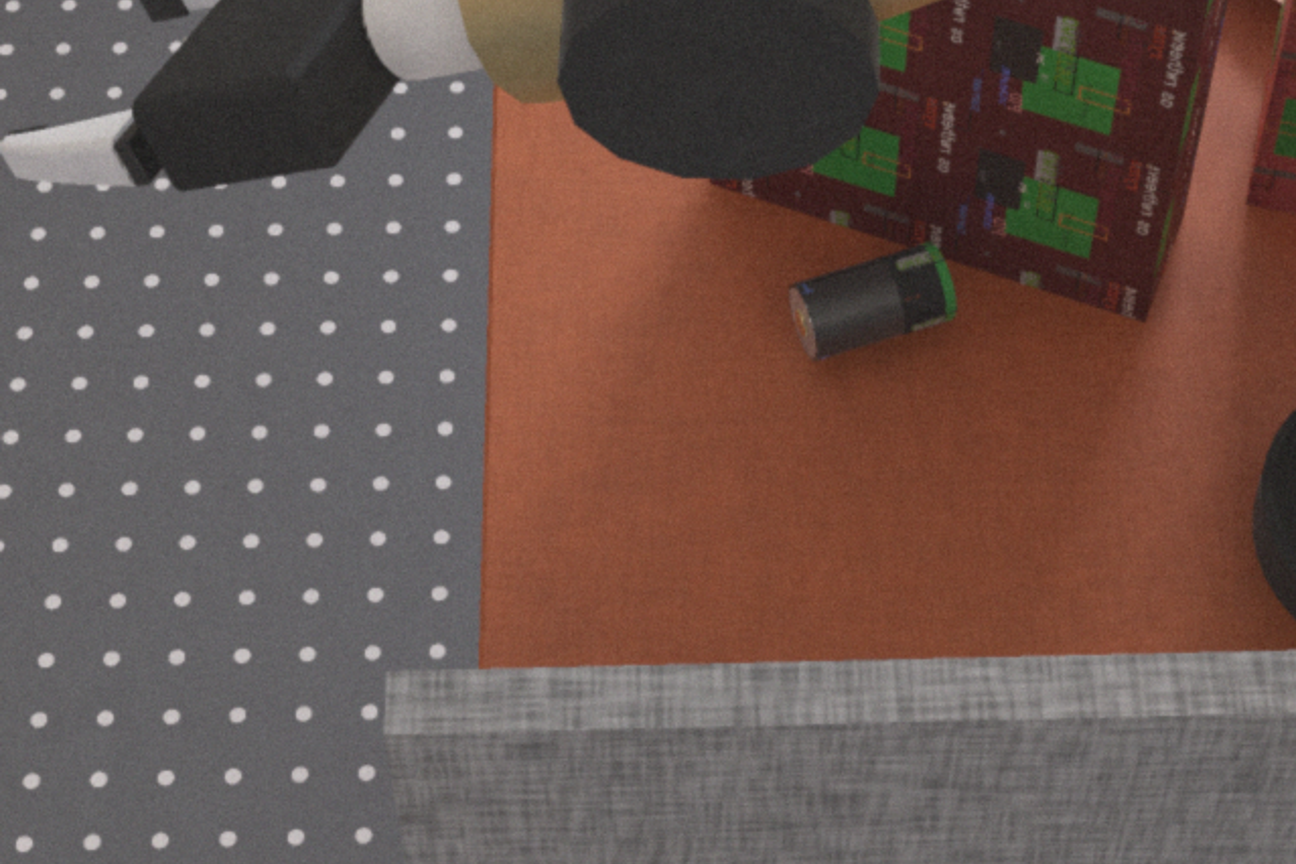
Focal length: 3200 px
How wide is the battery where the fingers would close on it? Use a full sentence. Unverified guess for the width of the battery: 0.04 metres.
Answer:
The width across the battery works out to 0.03 metres.
